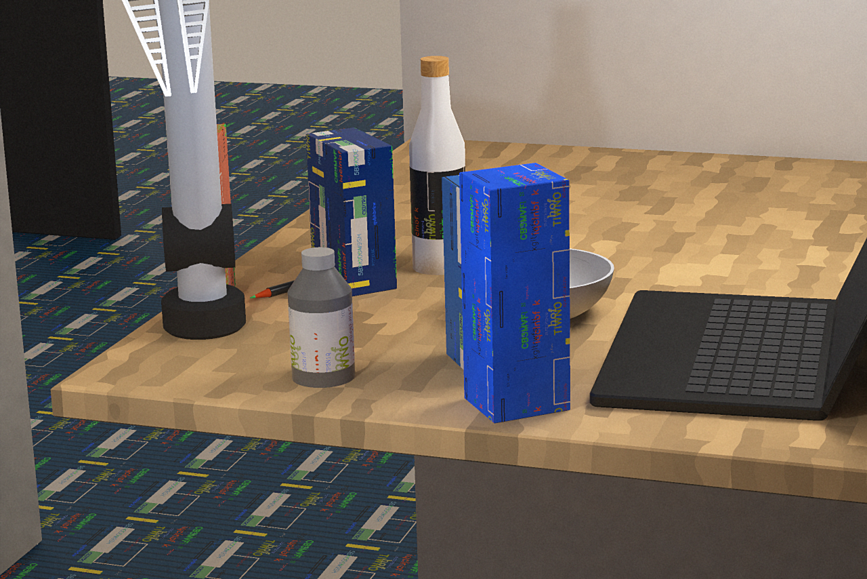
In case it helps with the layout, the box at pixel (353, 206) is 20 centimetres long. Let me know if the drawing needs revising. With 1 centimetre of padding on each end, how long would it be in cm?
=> 22 centimetres
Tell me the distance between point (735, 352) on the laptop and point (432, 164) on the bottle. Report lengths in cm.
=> 48 centimetres
